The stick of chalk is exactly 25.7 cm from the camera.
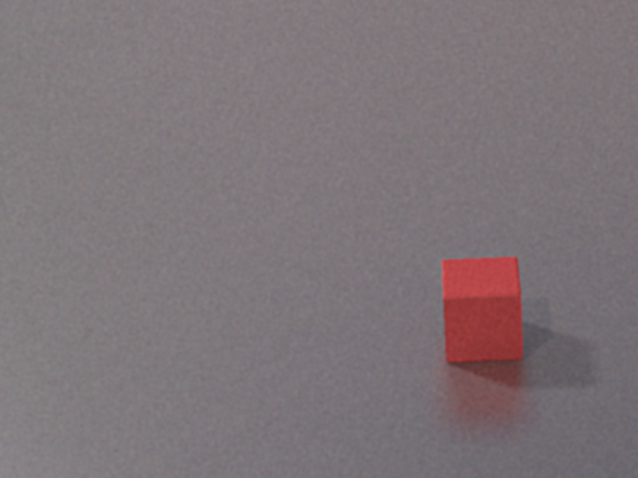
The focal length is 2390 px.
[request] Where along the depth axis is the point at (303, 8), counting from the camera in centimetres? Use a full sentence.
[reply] The distance between the lens and the point at (303, 8) is 100.9 cm.
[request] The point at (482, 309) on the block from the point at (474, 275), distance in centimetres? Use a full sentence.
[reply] Going straight from the point at (482, 309) on the block to the point at (474, 275) covers 1.4 cm.
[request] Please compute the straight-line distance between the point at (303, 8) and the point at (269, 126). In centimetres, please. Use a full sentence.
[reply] The straight-line distance between the point at (303, 8) and the point at (269, 126) is 11 cm.
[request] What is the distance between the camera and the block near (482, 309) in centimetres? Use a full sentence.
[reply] The z-distance from the camera to the block near (482, 309) is 75 cm.
